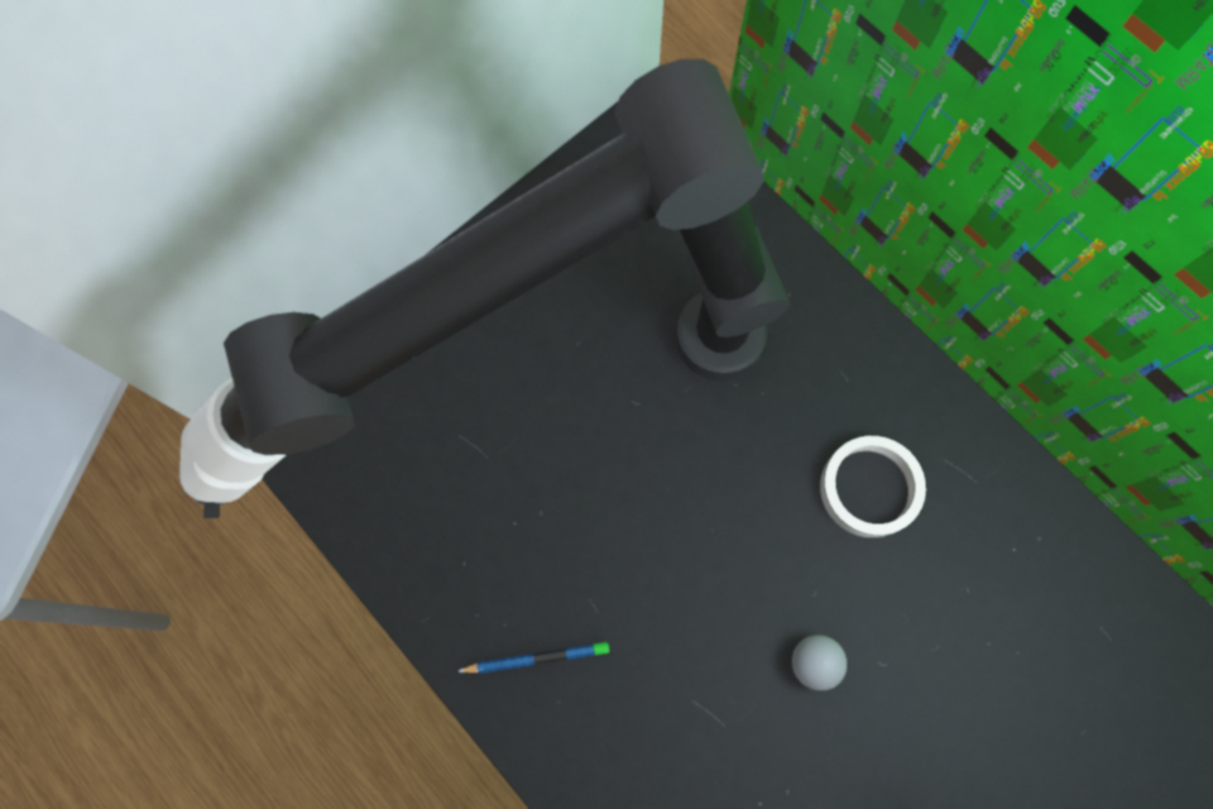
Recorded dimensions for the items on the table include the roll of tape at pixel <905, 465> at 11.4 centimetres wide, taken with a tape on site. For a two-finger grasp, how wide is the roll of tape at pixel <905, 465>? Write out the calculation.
True size = 11.4 cm (as stated)
Answer: 11.4 cm
